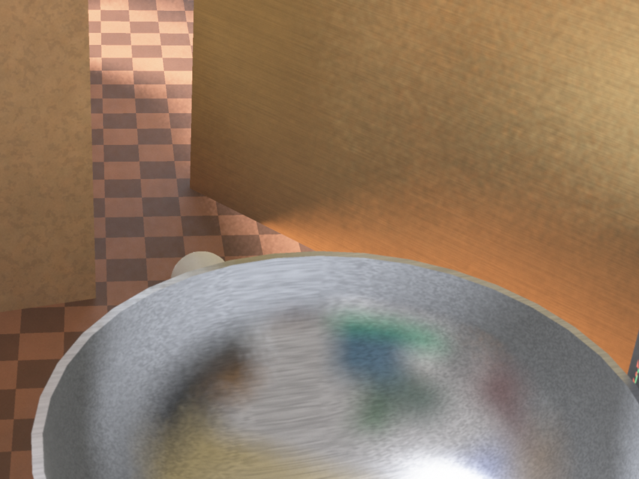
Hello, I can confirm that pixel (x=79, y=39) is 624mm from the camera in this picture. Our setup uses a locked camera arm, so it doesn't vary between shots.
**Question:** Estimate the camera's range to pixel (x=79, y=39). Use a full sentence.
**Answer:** Relative to the camera, pixel (x=79, y=39) sits at a depth of 624mm.

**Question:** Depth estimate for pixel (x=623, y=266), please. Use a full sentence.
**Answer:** Pixel (x=623, y=266) has a depth from the camera of 631mm.

